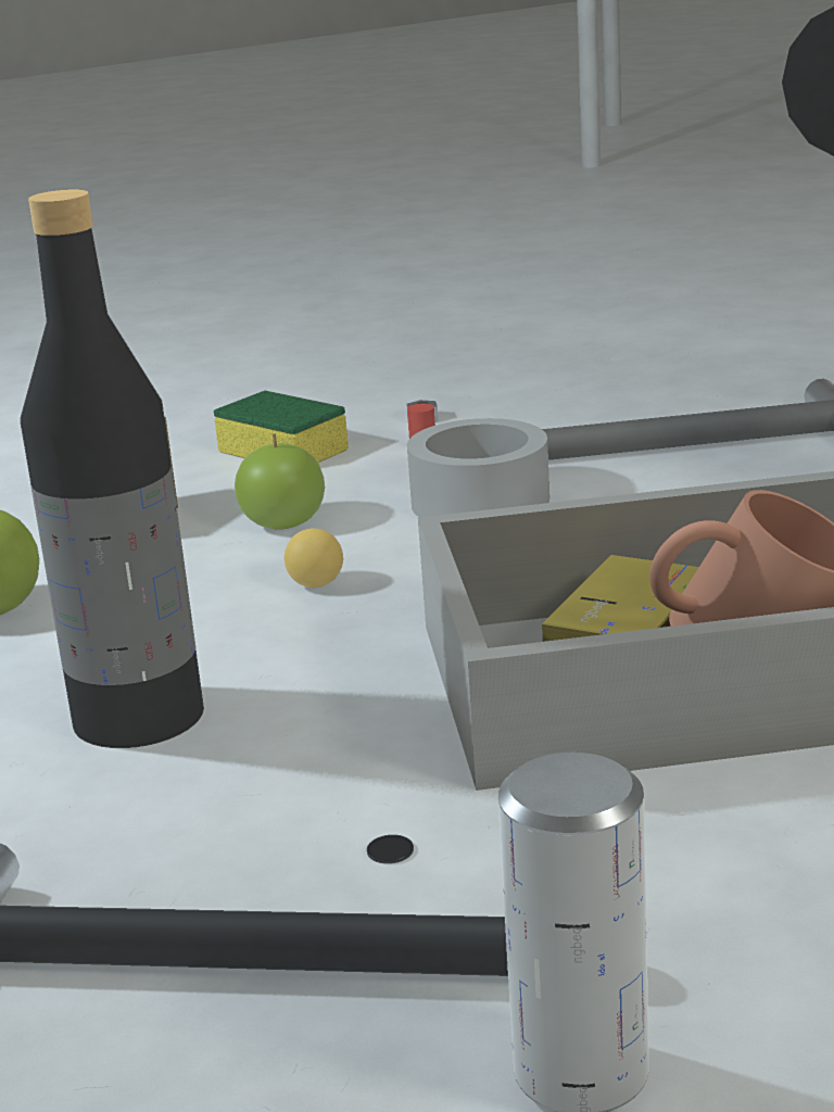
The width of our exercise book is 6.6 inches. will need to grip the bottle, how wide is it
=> 2.9 inches
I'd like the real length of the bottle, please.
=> 12 inches
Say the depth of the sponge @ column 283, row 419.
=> 52.1 inches
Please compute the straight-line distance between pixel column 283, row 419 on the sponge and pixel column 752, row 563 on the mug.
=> 21.9 inches
